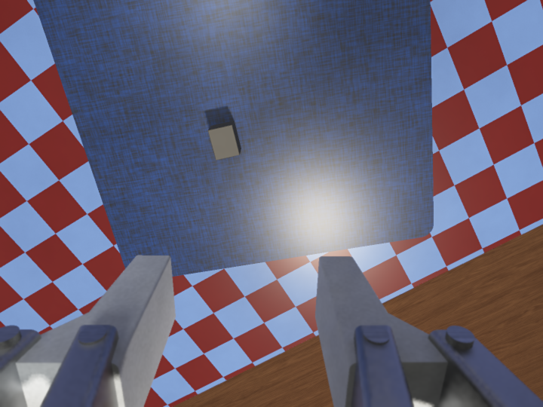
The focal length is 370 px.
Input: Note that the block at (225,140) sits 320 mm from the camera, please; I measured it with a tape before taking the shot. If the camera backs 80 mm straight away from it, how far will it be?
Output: 400 mm
